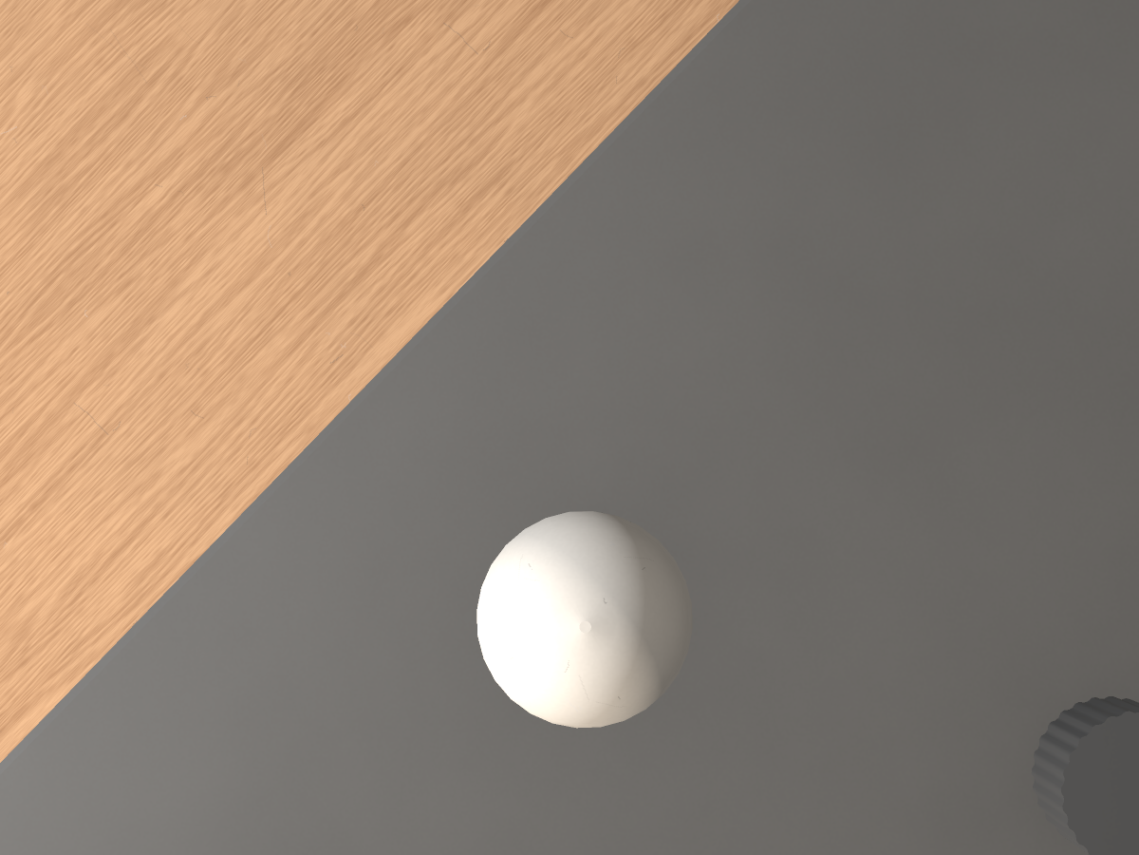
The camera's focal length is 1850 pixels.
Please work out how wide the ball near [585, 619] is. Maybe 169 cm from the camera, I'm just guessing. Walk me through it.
Depth ≈ 35.8 cm
Edge pixels: (503, 689), (665, 550)
Size in pixels = √((665 − 503)² + (689 − 550)²) = 213 px
True size = depth × size in pixels / focal length = 35.8 × 213 / 1850 = 4.1 cm
